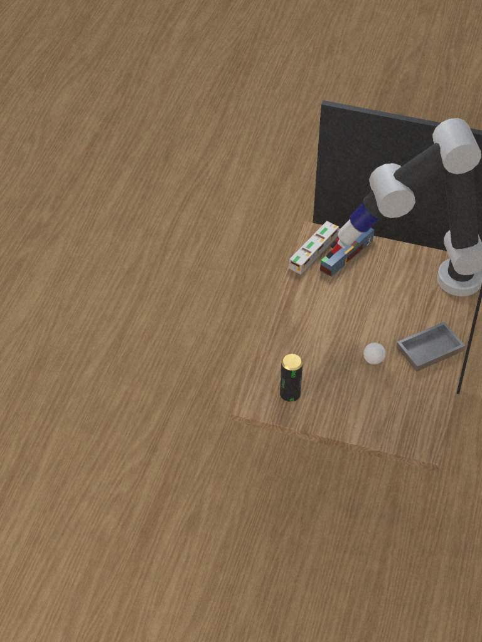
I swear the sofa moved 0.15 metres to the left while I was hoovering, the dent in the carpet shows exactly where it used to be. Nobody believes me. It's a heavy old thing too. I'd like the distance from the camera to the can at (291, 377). 2.92 metres
